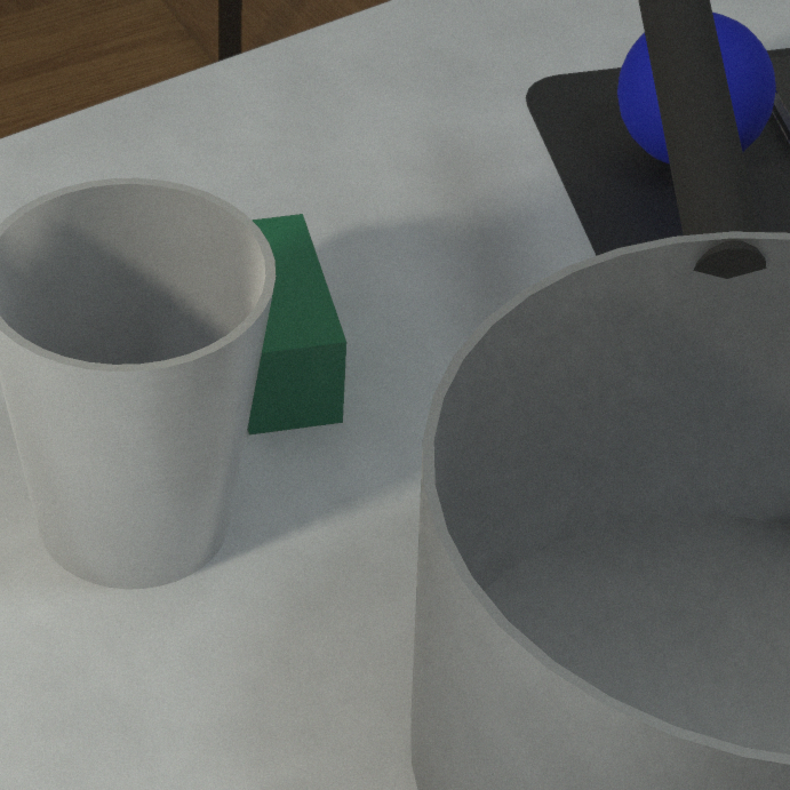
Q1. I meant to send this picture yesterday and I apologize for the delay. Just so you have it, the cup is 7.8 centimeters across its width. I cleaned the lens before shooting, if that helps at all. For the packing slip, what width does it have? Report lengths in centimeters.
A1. 7.8

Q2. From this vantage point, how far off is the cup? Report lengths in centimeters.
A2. 73.4

